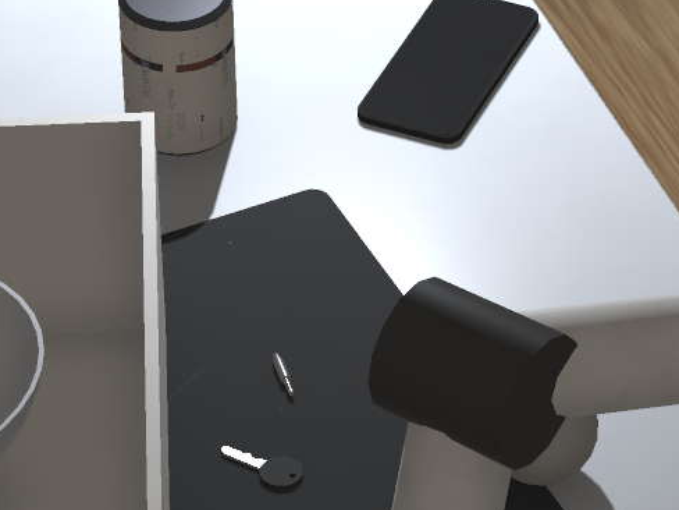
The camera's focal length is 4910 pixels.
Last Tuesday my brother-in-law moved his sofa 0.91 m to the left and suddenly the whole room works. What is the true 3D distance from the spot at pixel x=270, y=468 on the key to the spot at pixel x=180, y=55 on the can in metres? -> 0.32
